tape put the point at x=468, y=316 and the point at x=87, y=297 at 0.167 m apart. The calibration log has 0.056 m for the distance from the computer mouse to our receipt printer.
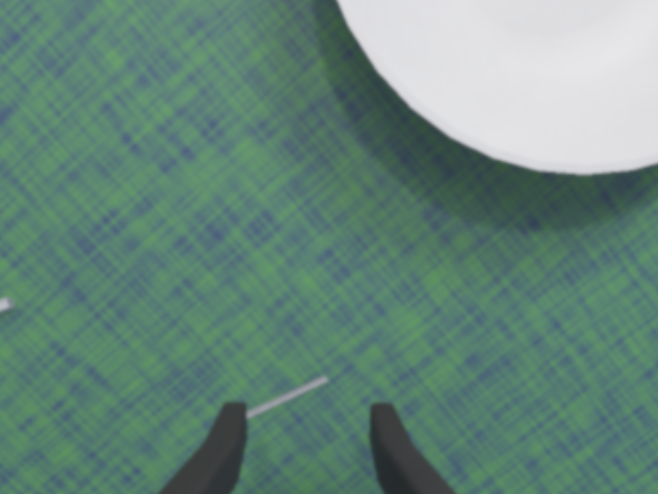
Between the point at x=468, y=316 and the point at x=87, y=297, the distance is 0.167 m.
